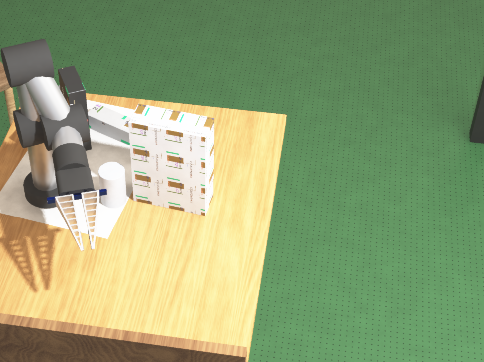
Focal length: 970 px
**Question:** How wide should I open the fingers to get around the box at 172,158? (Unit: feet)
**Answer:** 0.6 feet

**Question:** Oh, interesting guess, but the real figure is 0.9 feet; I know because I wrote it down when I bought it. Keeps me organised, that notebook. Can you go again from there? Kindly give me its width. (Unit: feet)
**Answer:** 0.9 feet

